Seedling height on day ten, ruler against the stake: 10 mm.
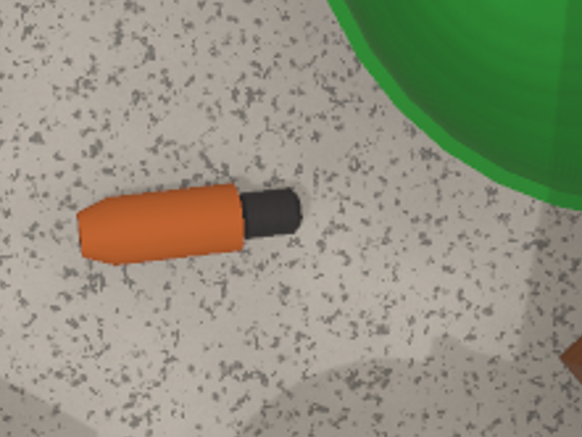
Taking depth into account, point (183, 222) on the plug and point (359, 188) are 46 mm apart.
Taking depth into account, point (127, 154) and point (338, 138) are 49 mm apart.
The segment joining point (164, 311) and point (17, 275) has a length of 35 mm.
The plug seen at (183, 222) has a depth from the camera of 251 mm.
